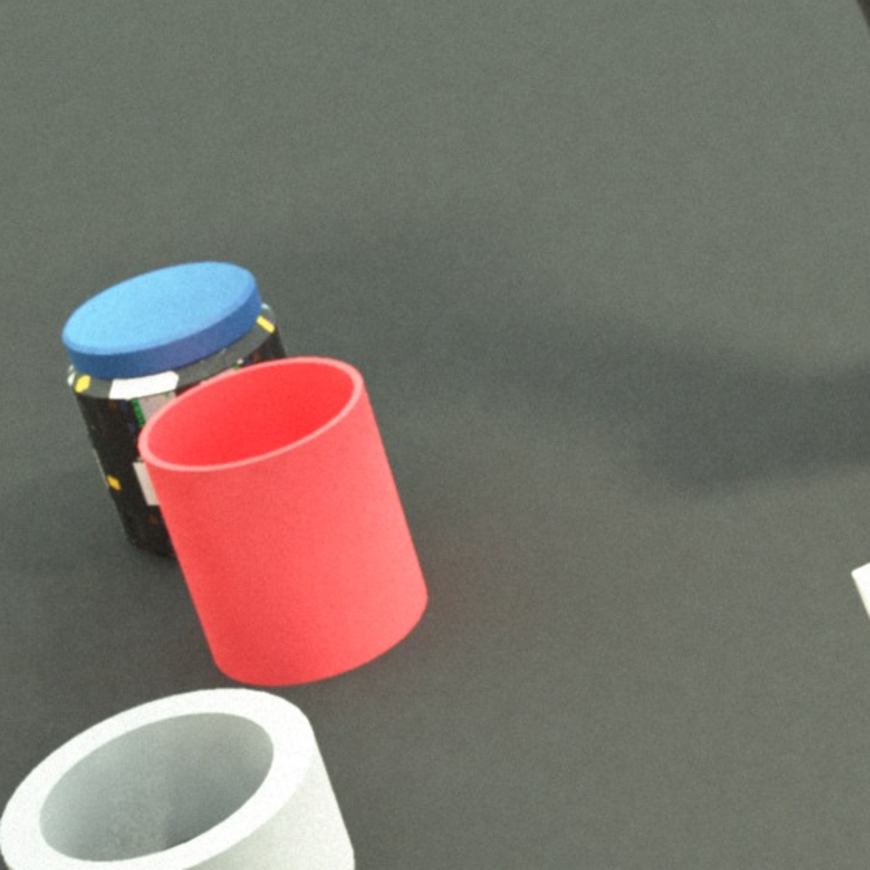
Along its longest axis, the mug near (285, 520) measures 4.9in.
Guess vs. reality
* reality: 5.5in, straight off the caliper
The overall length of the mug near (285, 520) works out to 5.5in.
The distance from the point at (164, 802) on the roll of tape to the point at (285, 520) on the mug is 4.9in.
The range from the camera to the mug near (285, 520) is 36.7in.
